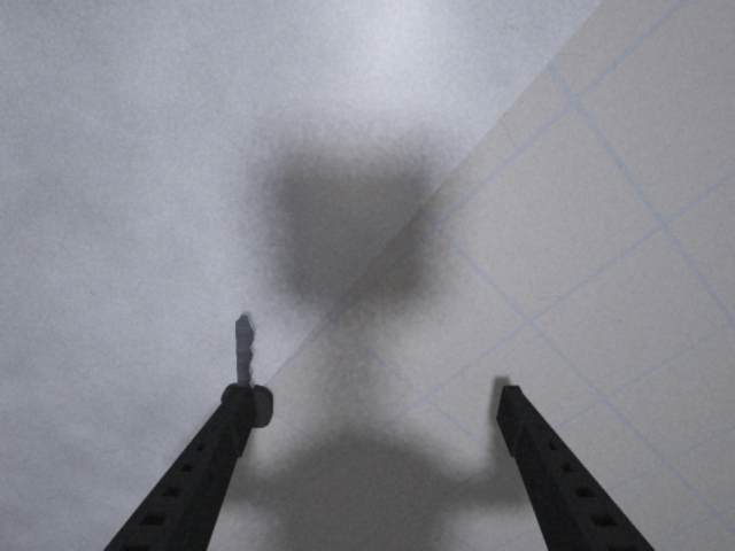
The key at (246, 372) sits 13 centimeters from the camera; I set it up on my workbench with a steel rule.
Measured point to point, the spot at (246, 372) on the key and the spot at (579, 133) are 13 centimeters apart.
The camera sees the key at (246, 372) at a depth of 13 centimeters.
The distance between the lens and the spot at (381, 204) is 11 centimeters.
